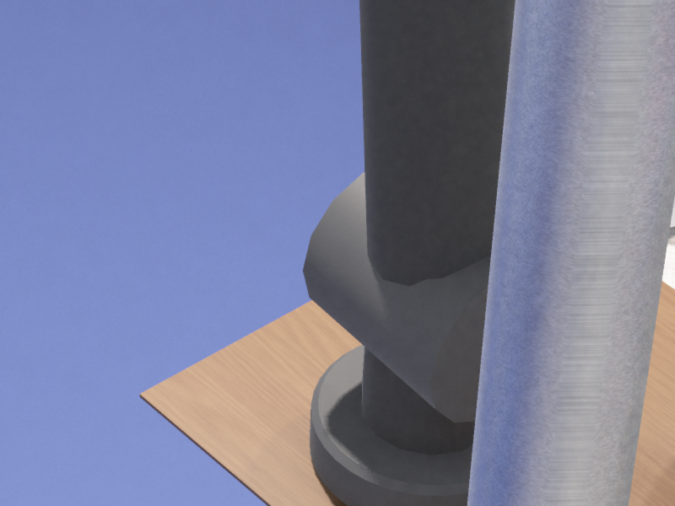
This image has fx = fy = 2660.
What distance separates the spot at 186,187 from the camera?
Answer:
2.69 m
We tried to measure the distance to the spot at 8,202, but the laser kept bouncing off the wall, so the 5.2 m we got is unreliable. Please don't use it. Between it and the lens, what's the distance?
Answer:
2.67 m
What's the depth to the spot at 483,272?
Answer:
1.38 m
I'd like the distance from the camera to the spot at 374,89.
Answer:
1.33 m
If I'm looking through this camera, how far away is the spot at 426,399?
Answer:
1.41 m
